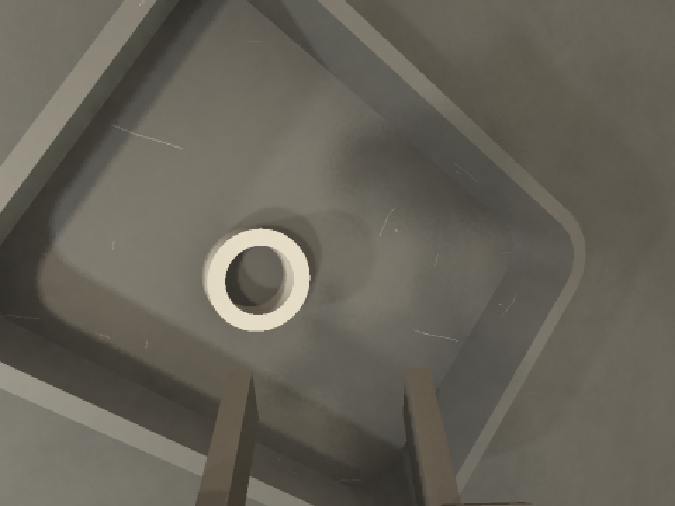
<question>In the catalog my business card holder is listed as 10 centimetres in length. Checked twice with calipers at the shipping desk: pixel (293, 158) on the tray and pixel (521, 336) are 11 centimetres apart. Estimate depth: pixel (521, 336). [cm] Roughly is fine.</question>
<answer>20</answer>
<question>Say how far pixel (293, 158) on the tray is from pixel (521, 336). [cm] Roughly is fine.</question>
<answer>11</answer>
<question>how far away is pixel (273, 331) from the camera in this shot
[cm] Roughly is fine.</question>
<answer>19</answer>
